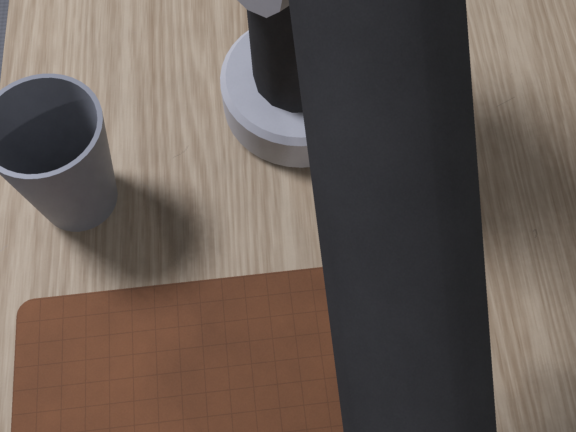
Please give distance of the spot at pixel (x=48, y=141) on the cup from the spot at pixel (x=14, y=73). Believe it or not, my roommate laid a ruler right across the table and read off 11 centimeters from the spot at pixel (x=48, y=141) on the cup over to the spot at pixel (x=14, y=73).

11 centimeters

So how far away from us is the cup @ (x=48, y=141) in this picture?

54.7 centimeters

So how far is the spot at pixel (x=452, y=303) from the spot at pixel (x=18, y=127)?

33.6 centimeters

